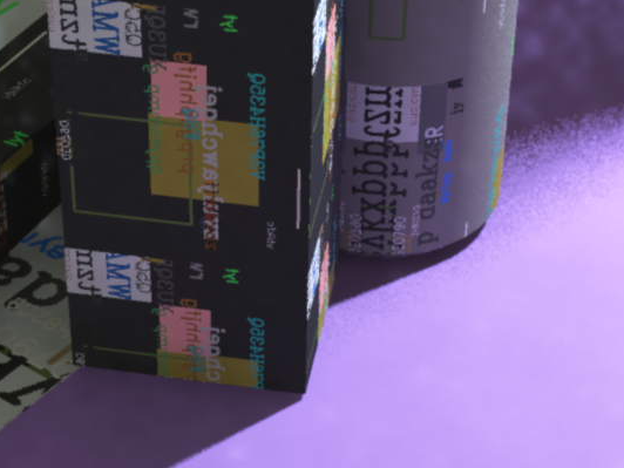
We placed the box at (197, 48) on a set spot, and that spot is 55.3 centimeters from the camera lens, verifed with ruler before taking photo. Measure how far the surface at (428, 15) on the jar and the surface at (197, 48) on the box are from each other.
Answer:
Roughly 9.6 centimeters.
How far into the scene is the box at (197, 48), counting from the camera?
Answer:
55.3 centimeters.
